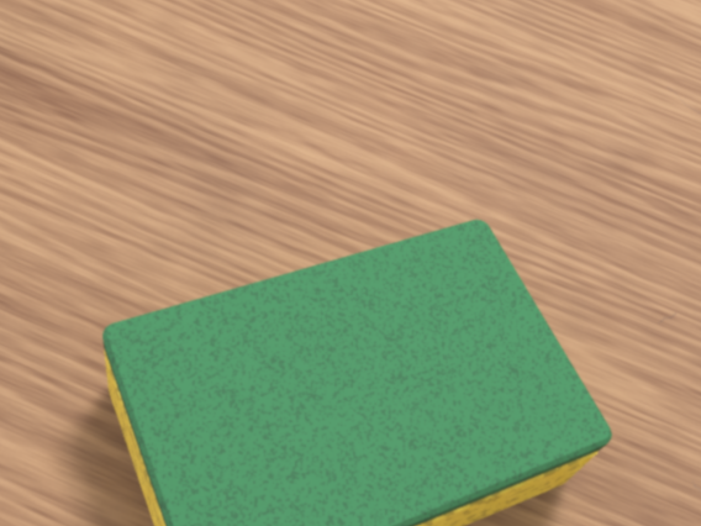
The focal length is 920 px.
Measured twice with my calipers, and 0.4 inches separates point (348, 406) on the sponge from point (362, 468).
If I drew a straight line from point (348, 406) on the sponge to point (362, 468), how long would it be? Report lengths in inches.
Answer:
0.4 inches
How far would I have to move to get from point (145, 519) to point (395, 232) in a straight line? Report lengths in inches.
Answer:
3 inches
